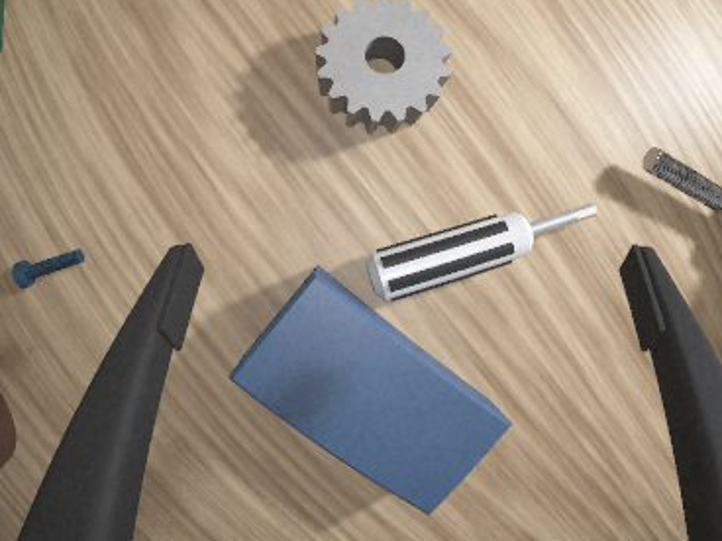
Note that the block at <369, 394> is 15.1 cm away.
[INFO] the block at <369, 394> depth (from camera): 15.1 cm
